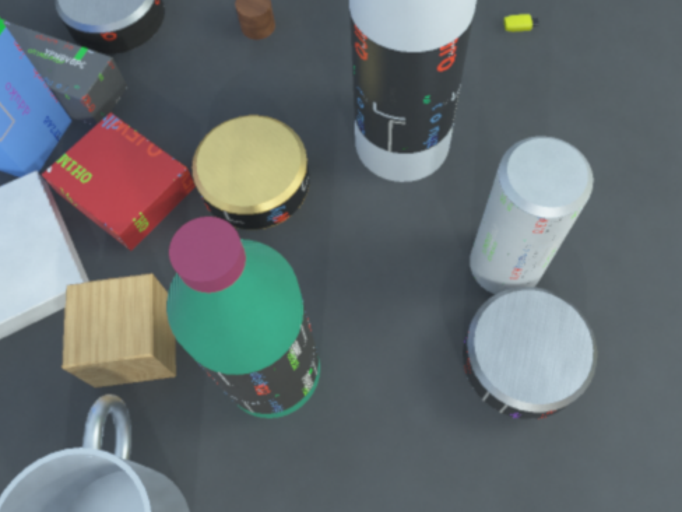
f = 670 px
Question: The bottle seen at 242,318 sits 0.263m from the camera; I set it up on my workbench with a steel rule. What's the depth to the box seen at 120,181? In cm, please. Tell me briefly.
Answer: The depth is 42.6 centimetres.

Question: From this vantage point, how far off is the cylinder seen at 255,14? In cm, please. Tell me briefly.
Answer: That's 47.6 centimetres.

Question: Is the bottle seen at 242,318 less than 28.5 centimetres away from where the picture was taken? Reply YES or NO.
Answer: YES

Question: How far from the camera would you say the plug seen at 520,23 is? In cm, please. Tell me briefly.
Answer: Depth: 48.5 centimetres.

